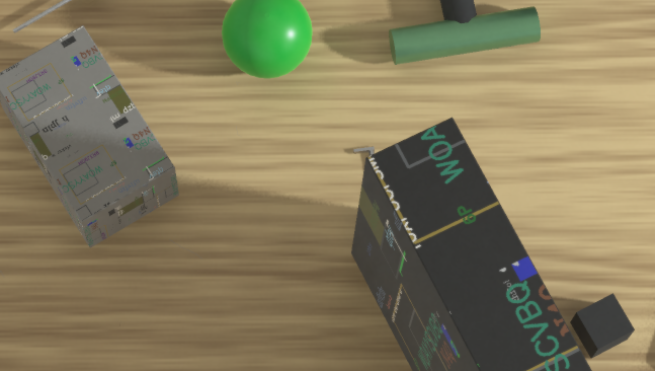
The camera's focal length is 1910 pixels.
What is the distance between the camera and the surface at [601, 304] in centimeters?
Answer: 136
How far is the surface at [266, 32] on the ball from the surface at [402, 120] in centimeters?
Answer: 13
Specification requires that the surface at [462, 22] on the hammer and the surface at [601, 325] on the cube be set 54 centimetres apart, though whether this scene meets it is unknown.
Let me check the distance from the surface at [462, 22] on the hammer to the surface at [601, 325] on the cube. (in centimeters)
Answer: 25
